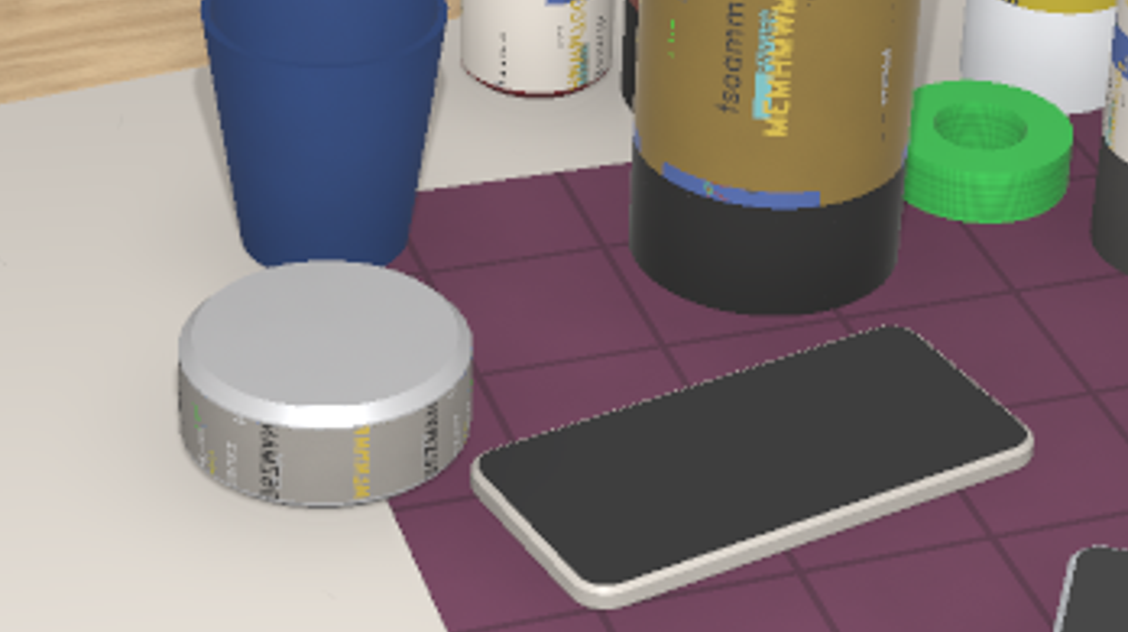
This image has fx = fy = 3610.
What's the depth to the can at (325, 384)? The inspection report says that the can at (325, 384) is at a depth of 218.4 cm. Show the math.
Distance = 218.4 cm, as given
So the depth is 218.4 cm.
